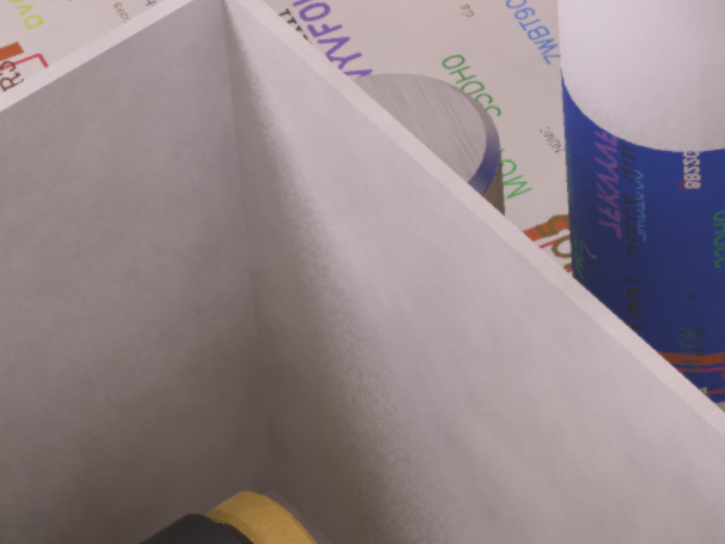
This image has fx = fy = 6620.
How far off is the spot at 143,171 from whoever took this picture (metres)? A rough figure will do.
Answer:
roughly 1.9 meters
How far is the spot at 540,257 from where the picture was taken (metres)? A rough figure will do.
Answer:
roughly 1.8 meters
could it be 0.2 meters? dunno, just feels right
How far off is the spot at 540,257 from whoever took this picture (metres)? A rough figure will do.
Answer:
roughly 1.8 meters
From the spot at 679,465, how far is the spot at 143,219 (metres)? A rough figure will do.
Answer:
roughly 0.2 meters
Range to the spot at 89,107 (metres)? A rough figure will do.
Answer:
roughly 1.9 meters
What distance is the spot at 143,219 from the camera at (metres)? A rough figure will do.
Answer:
roughly 1.9 meters
